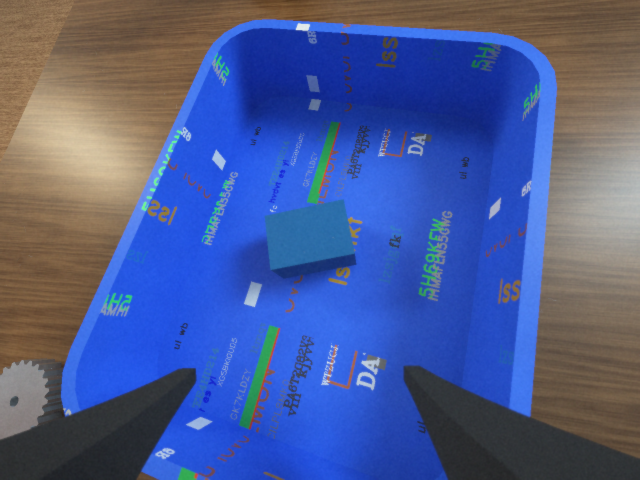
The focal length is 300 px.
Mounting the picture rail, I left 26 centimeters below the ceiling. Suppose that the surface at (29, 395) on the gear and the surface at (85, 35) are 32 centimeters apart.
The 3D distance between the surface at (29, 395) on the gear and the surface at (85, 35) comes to 32 centimeters.
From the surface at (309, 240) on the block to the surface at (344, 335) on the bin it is 6 centimeters.
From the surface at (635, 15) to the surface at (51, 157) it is 46 centimeters.
